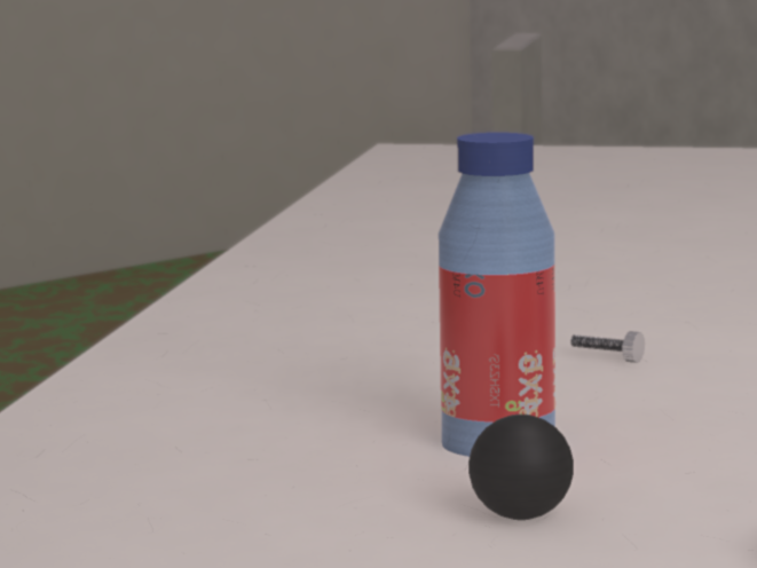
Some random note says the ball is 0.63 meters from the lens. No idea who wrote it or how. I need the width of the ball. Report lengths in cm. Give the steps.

Depth ≈ 80.4 cm
Endpoints: (468, 466), (573, 466)
Size in pixels = 573 − 468 = 105 px
Focal length ≈ 2270 px
True size = depth × size in pixels ÷ focal length = 80.4 × 105 ÷ 2270 = 3.7 cm
